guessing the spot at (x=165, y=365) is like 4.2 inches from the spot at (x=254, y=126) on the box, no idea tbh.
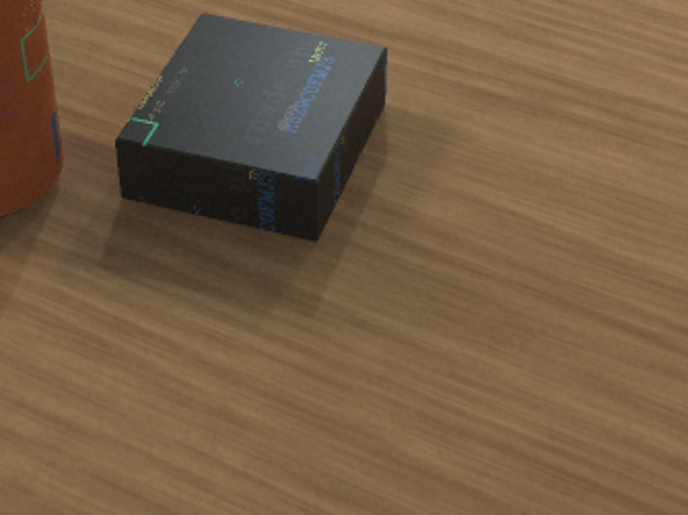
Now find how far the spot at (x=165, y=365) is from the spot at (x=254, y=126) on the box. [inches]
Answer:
3.7
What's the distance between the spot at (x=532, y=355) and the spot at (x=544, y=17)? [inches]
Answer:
7.5
